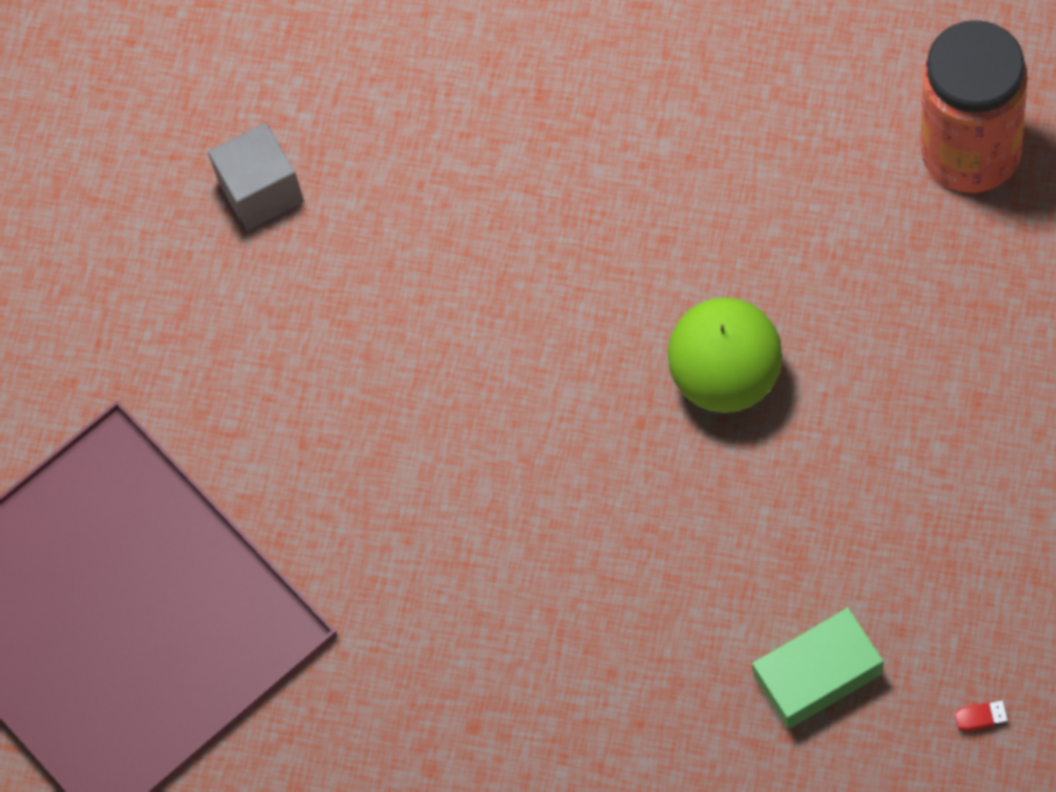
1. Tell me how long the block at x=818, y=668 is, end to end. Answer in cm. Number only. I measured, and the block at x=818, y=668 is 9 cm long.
9
